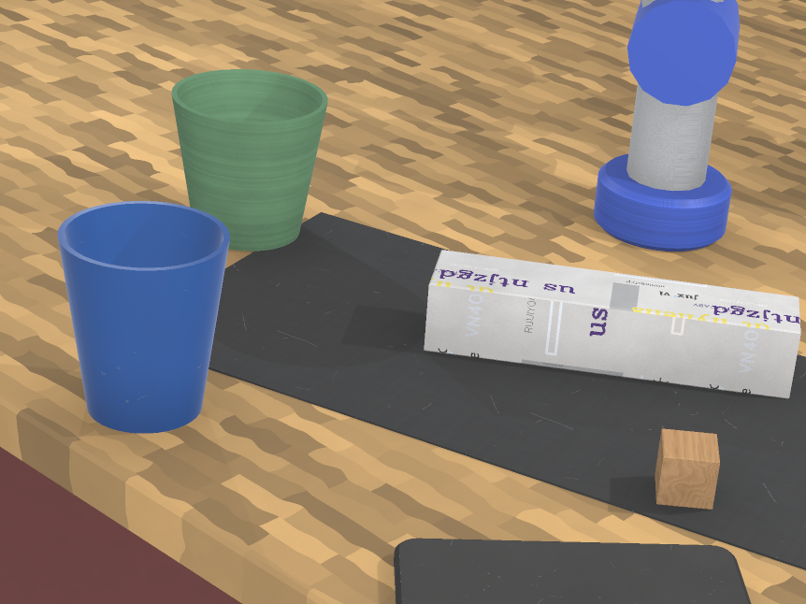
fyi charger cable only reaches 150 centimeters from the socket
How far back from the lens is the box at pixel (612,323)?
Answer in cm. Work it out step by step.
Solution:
Actual size ≈ 5.7 cm
Edge pixels: (606, 374), (619, 273)
Size in the image = √((619 - 606)² + (374 - 273)²) = 102 px
Focal length ≈ 1870 px
Distance from the camera = focal length · actual size / size in the image = 1870 · 5.7 / 102 = 104.5 cm
